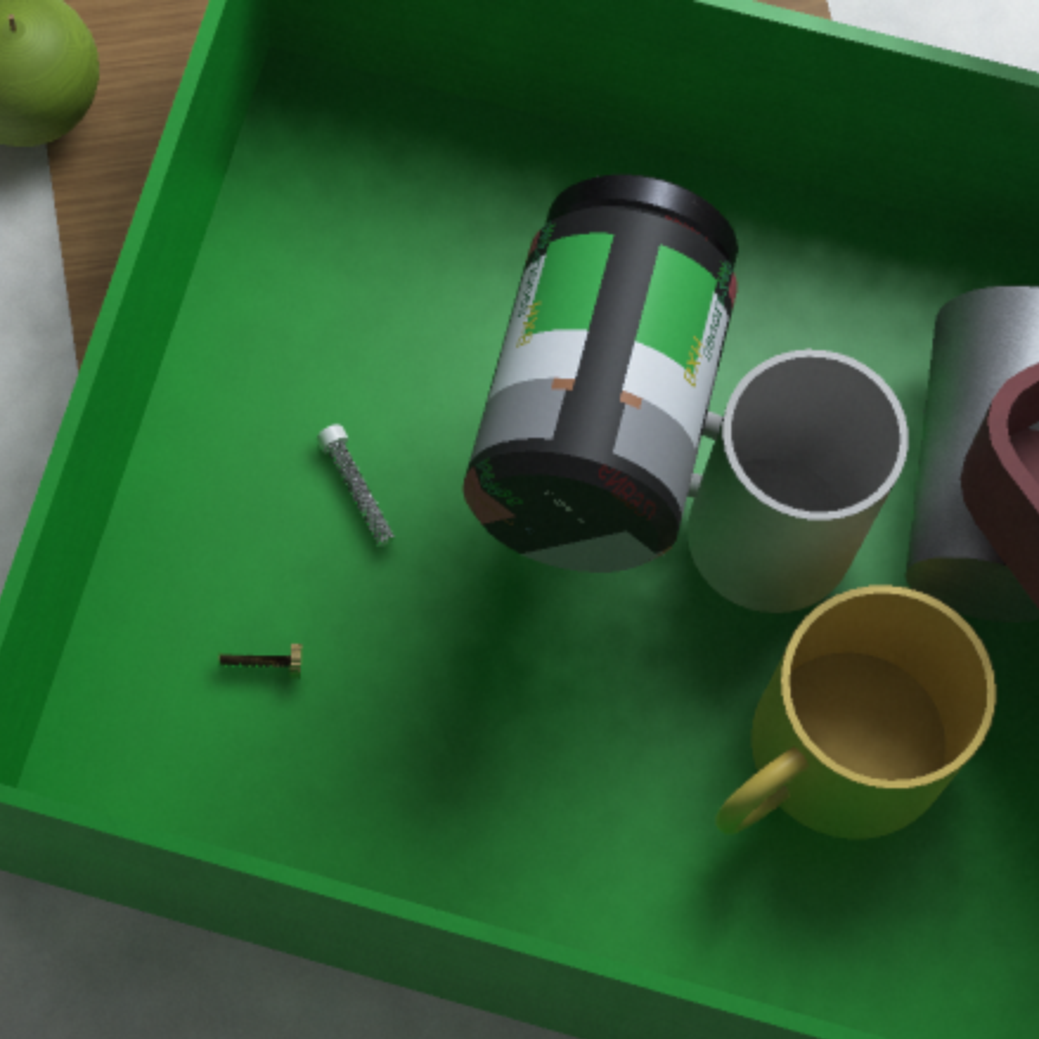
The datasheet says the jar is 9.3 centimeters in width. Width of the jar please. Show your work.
True span = 9.3 cm (as stated)
There's nothing to calculate: the width is 9.3 cm.
